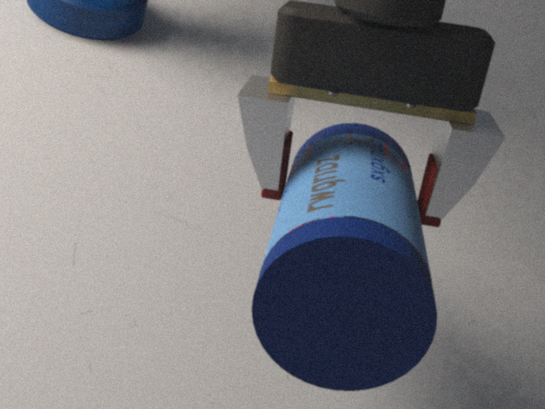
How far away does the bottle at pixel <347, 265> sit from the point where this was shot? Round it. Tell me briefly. Approximately 8 inches.
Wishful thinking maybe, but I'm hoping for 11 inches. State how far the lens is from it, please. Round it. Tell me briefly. 8 inches.
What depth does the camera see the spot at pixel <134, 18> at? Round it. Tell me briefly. The spot at pixel <134, 18> sits about 23 inches away.
